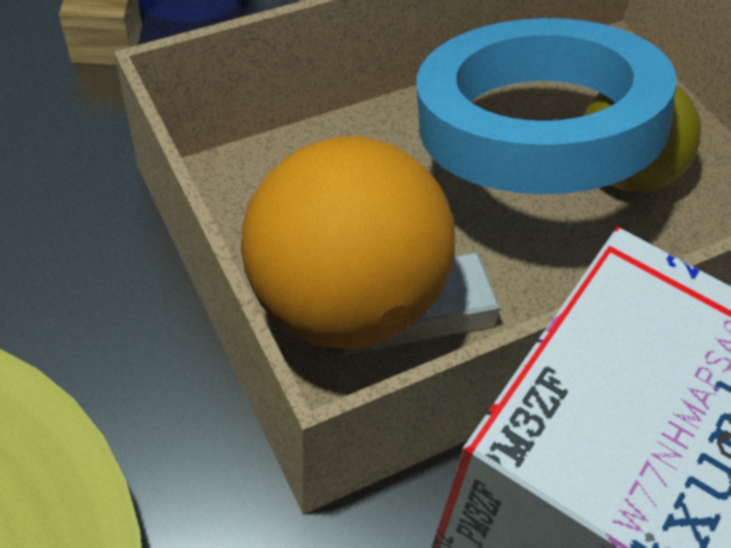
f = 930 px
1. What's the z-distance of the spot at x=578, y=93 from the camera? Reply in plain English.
Measured from the camera, the spot at x=578, y=93 is 0.513 m away.
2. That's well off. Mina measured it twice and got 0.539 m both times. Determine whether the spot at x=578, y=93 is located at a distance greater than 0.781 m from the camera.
no
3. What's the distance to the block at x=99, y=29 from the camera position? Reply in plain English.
In camera coordinates, the block at x=99, y=29 has a depth of 0.515 m.
